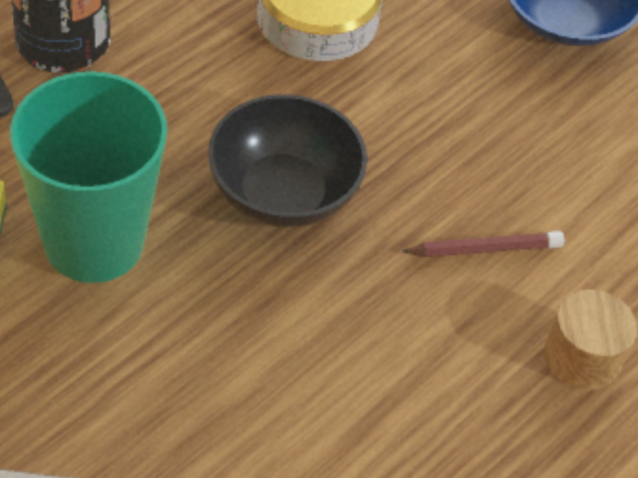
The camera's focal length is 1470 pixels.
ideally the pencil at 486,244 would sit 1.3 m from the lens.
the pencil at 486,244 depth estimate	0.924 m.
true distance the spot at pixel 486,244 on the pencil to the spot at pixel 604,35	0.189 m.
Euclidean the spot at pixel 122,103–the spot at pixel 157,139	0.035 m.
